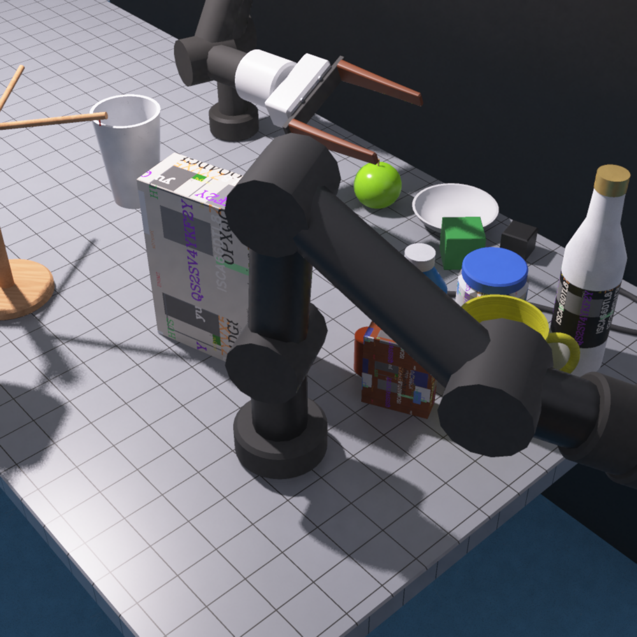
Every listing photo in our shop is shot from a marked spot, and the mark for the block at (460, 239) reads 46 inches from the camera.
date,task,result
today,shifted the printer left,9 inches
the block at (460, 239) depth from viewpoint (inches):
46
